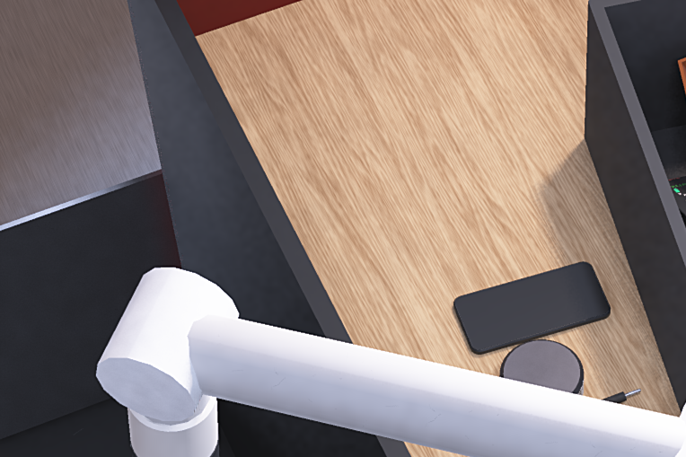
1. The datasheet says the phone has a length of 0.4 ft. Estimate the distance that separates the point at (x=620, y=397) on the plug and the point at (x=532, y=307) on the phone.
0.4 ft
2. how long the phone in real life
0.4 ft
